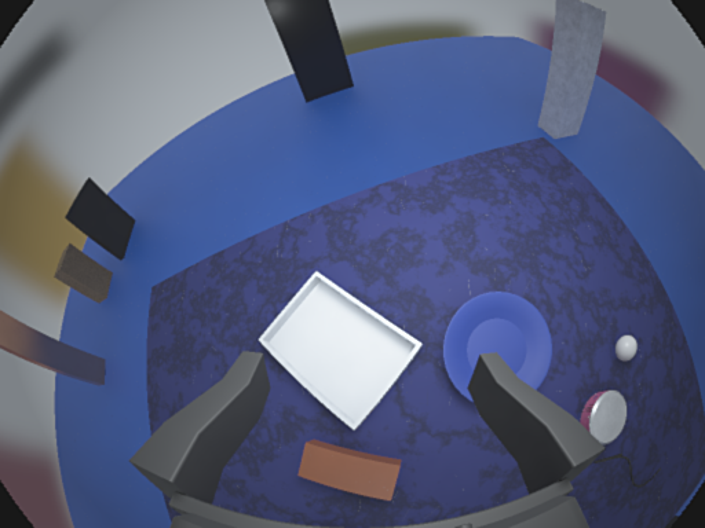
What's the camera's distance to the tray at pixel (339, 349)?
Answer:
15 inches or so.
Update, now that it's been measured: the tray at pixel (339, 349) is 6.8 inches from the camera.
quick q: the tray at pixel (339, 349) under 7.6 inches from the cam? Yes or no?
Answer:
yes
